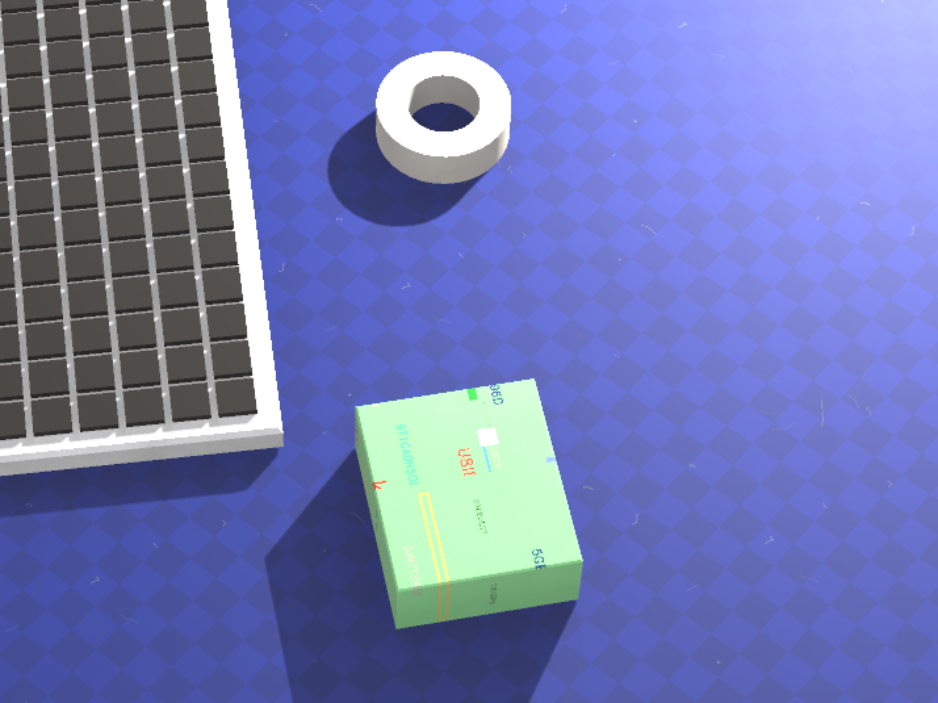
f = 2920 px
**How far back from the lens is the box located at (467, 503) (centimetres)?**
115

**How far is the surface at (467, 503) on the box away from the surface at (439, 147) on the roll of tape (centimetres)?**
19

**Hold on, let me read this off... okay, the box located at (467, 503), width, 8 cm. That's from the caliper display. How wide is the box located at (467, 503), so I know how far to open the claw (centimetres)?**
8

